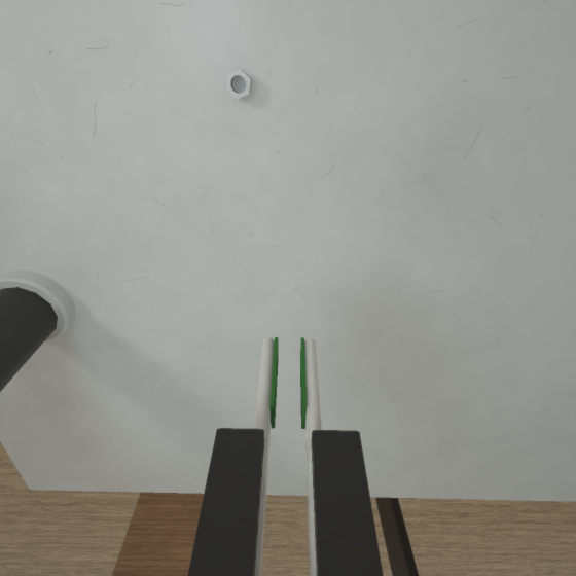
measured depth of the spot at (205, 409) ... 51.2 cm
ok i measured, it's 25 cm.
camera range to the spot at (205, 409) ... 25 cm
